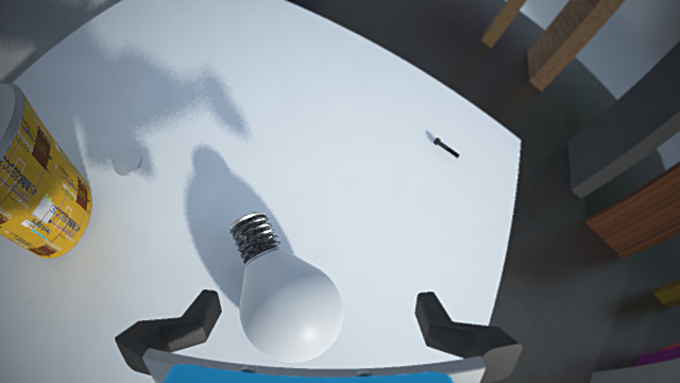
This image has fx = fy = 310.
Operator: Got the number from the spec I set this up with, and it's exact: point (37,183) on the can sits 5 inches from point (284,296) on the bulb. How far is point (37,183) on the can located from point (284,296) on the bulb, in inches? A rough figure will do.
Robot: 5 inches
